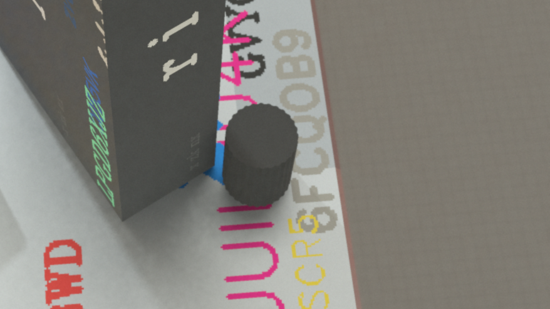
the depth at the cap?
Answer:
16 in
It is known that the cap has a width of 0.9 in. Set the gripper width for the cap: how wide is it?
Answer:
0.9 in
